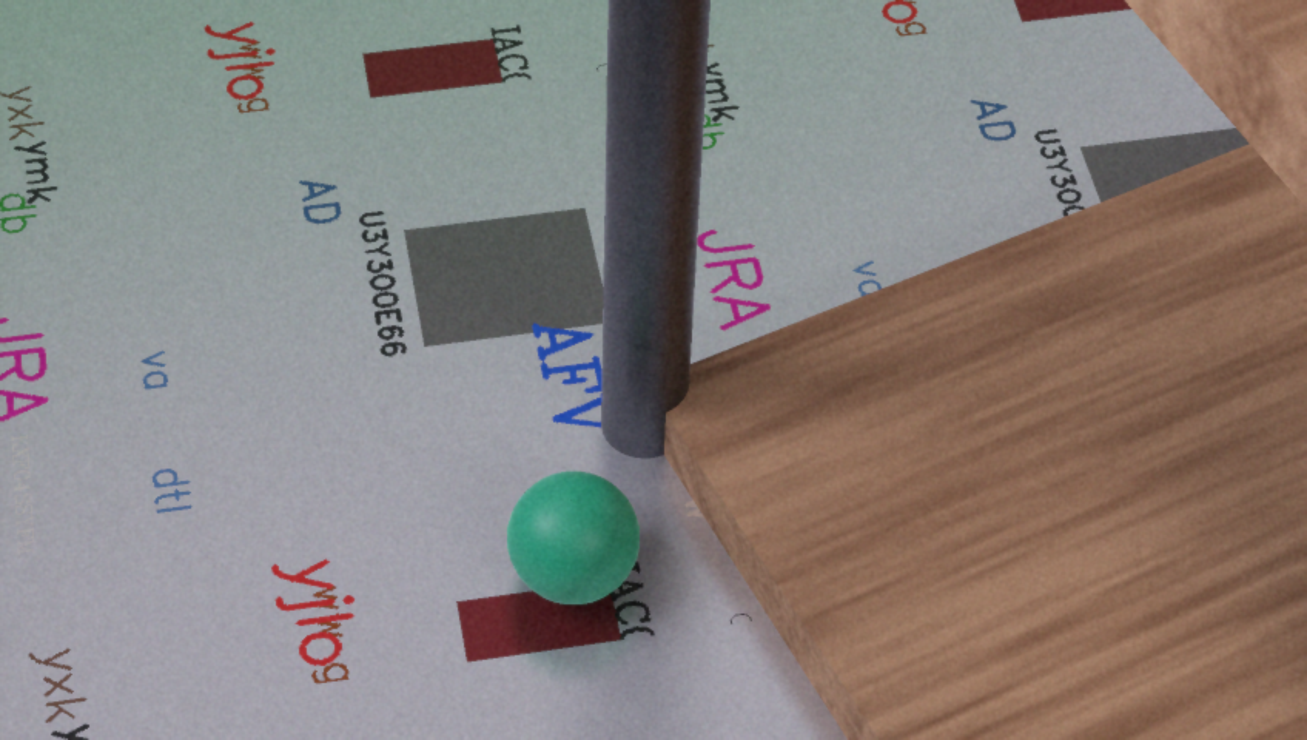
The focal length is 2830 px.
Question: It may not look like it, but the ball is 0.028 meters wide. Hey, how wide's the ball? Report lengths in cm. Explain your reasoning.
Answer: Physical size = 2.8 cm (your figure)
No estimate is needed, so the answer is 2.8 cm.
